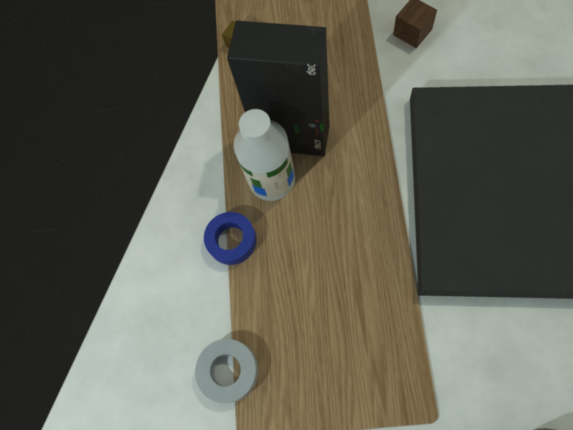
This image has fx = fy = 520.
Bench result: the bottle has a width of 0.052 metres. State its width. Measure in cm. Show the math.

True span = 5.2 cm, as given
No estimate is needed, so the answer is 5.2 cm.
